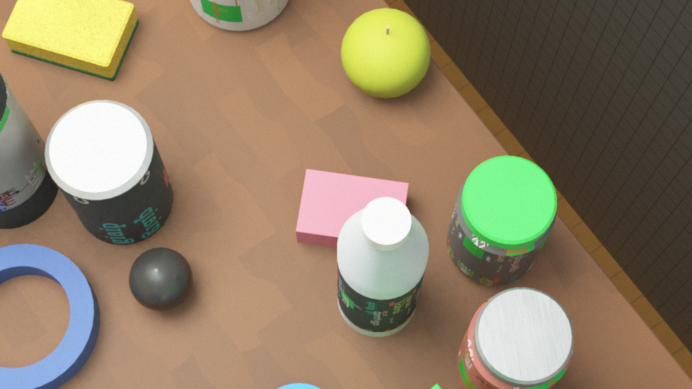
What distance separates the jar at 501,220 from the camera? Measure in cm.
77.3 centimetres.
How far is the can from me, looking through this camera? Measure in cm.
77.6 centimetres.
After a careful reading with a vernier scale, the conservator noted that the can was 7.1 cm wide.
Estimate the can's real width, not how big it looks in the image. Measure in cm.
7.1 centimetres.
